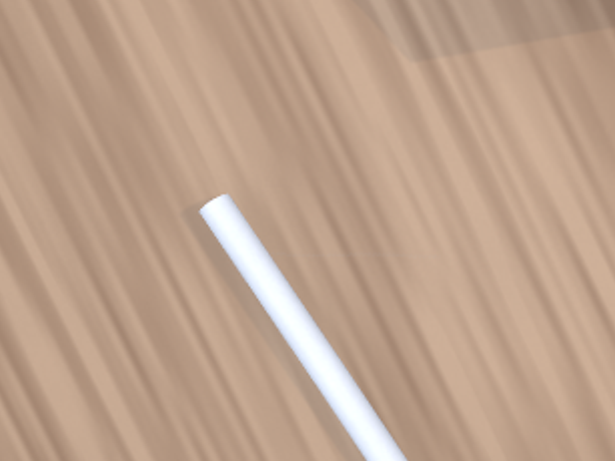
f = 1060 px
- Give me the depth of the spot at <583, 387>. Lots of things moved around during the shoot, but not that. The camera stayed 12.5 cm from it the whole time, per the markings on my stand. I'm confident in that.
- It's 12.5 cm away.
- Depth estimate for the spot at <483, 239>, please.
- It's 12.8 cm away.
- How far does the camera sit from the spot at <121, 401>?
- The camera is 14.2 cm from the spot at <121, 401>.
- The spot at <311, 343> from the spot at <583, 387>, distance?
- It comes to 3.4 cm.
